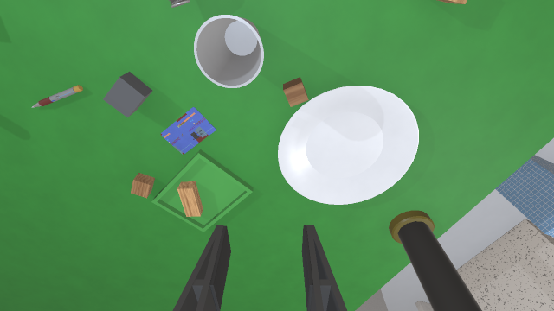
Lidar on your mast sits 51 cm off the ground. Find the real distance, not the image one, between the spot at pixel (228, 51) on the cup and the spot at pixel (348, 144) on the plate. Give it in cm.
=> Close to 25.2 cm.
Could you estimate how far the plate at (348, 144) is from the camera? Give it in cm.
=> The depth is 45.9 cm.
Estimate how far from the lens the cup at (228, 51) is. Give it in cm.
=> I'd estimate 36.8 cm.
